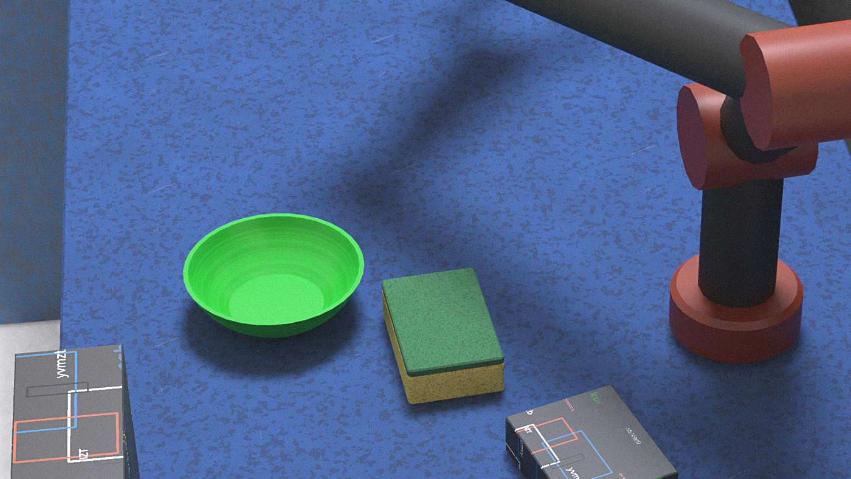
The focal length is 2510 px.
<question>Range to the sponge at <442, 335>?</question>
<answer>1.61 m</answer>
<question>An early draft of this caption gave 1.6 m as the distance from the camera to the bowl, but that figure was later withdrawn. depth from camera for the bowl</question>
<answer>1.7 m</answer>
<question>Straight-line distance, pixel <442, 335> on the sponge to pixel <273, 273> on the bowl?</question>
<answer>0.15 m</answer>
